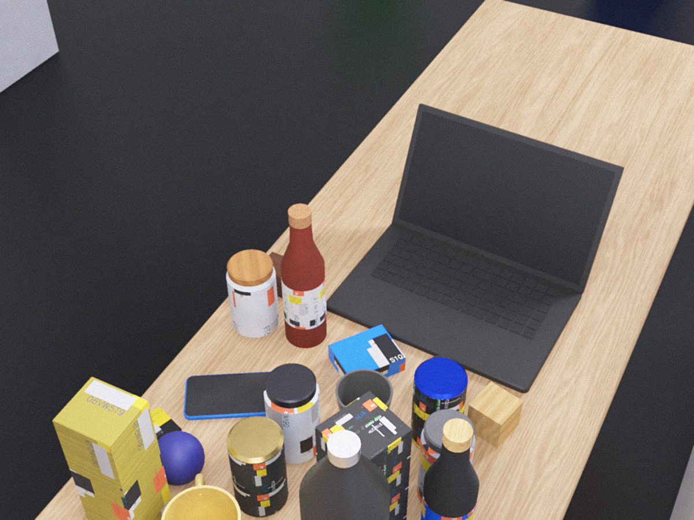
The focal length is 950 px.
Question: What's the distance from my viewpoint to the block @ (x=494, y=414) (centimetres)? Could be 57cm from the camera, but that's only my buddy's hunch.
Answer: 121.1cm

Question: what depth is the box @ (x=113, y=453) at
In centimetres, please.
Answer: 99.5cm

